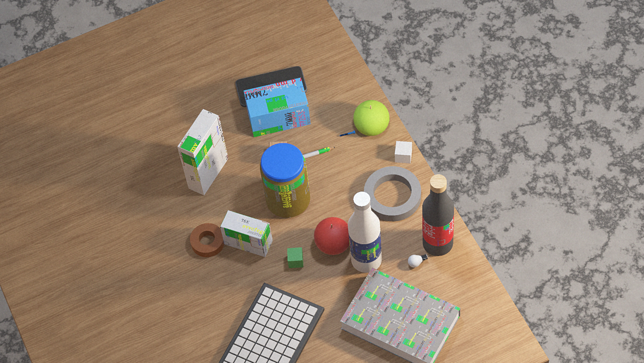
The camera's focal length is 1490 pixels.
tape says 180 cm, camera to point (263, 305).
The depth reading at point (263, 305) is 180 cm.
